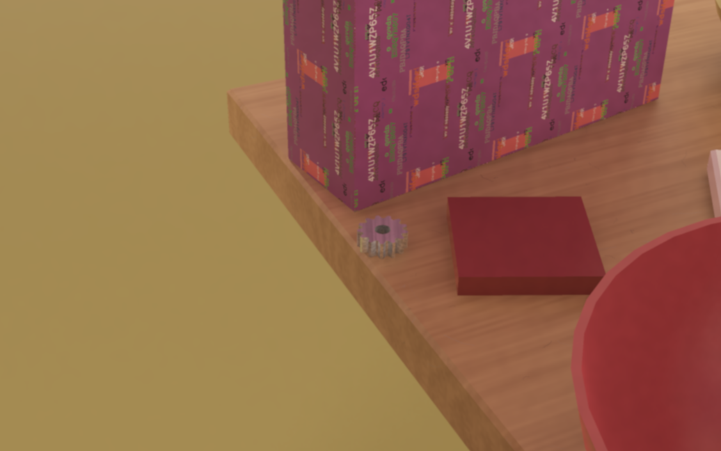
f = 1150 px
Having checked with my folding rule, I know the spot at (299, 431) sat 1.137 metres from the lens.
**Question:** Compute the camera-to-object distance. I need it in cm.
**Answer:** 113.7 centimetres

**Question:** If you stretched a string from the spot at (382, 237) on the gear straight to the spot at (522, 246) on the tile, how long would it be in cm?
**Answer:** 4.8 centimetres

